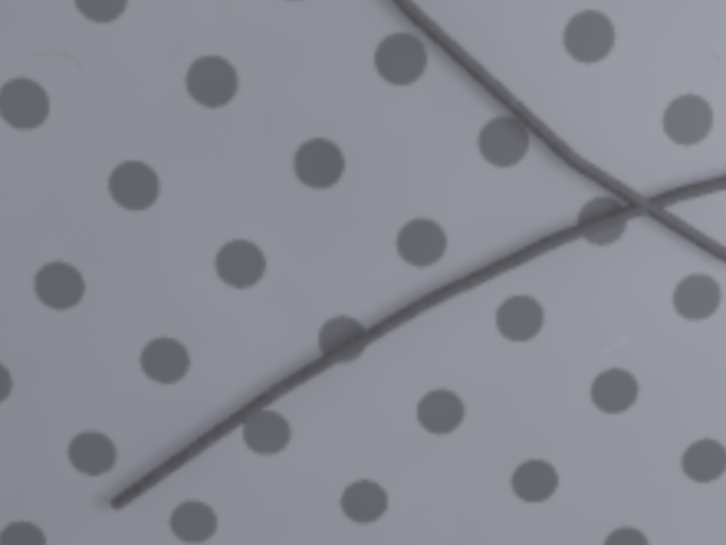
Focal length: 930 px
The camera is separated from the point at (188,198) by 23.8 centimeters.
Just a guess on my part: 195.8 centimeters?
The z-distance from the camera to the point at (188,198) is 23.8 centimeters.
